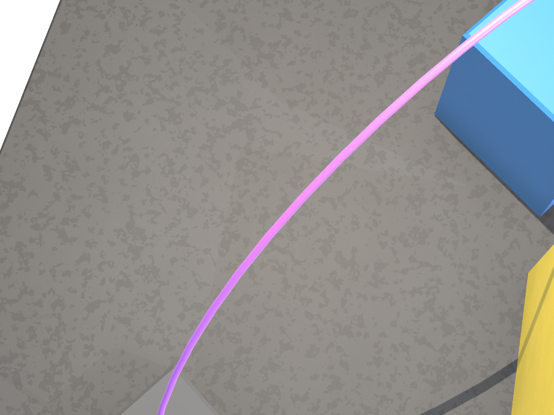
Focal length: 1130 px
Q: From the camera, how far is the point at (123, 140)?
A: approx. 685 mm
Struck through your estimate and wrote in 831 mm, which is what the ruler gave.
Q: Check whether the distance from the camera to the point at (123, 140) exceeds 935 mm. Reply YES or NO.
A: NO
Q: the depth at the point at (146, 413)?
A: approx. 740 mm
